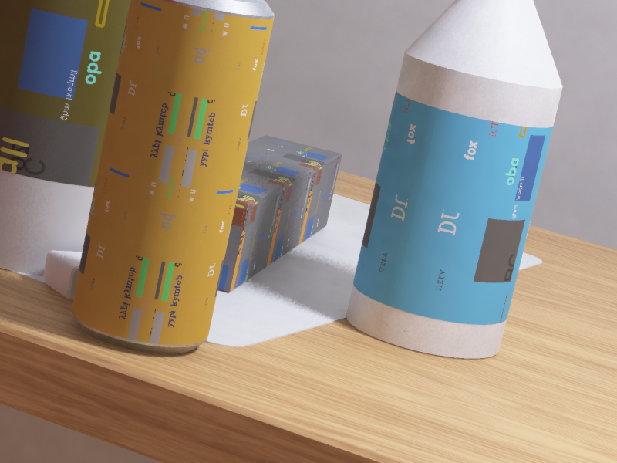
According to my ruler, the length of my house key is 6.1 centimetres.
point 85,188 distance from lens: 75.9 centimetres.
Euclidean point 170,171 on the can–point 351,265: 25 centimetres.
